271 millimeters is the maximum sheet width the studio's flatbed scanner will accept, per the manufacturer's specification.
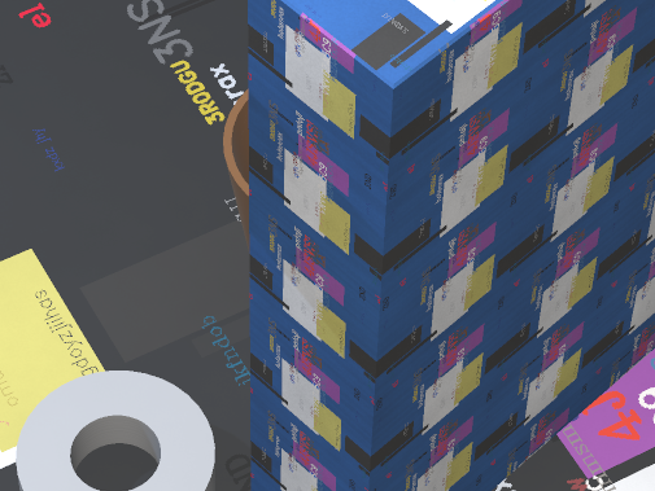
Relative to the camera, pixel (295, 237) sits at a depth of 831 millimeters.
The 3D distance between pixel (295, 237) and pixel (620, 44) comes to 113 millimeters.
